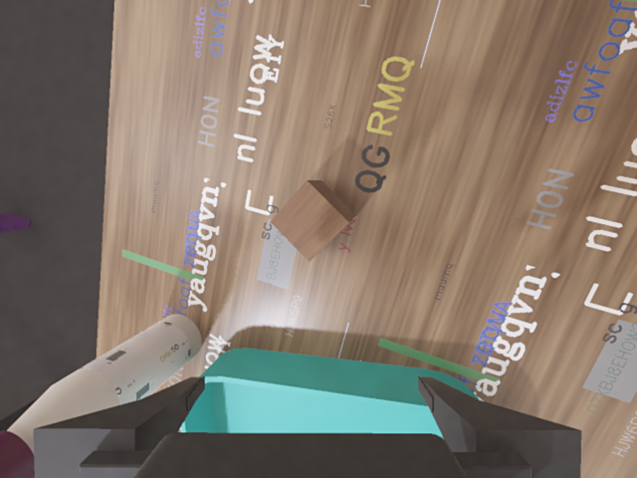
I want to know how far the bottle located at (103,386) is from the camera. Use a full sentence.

The depth of the bottle located at (103,386) is 18.2 centimetres.

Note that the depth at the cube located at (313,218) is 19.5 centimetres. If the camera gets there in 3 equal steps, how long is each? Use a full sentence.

Going by the figure you gave, it's 6.5 centimetres.

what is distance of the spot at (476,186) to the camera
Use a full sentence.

The distance from the camera to the spot at (476,186) is 20.2 centimetres.

